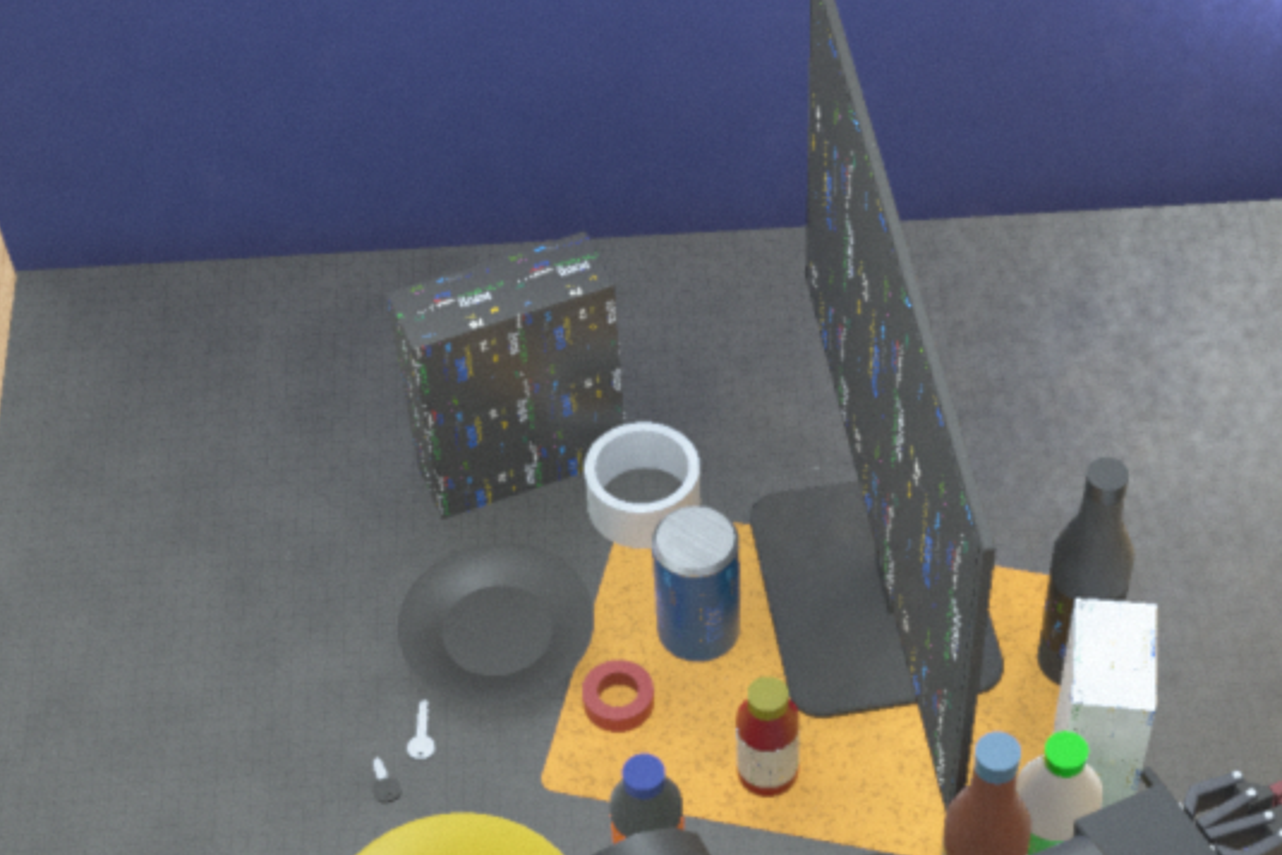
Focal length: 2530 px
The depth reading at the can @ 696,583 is 189 cm.
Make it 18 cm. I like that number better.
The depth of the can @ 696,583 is 189 cm.
